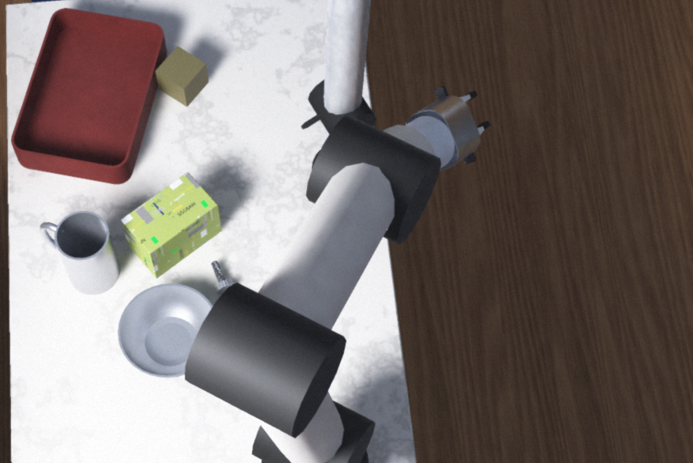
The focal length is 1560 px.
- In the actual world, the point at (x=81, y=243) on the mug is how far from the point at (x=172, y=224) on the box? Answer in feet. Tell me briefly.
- Roughly 0.5 ft in a straight line.
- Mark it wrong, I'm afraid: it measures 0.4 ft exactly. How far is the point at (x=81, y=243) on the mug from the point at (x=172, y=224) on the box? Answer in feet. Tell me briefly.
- From what you told me, 0.4 ft.
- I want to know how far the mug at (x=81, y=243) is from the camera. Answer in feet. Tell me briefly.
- Depth: 6.1 ft.
